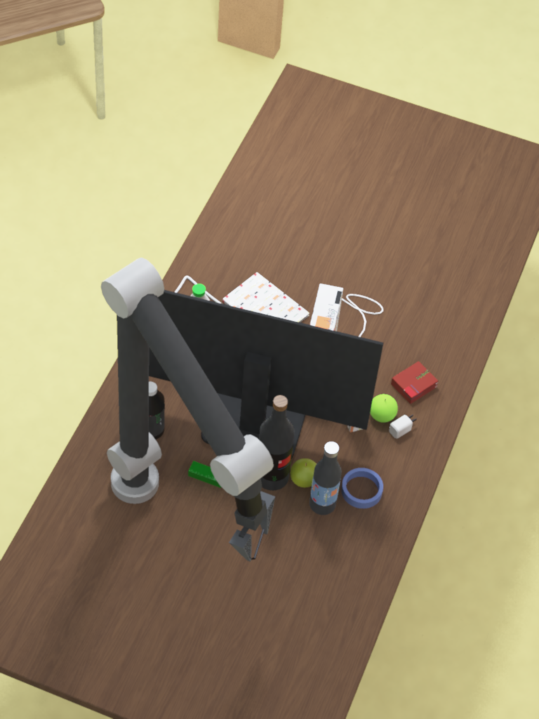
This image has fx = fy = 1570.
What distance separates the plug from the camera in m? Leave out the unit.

3.64

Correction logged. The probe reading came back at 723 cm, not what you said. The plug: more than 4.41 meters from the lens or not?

Yes.

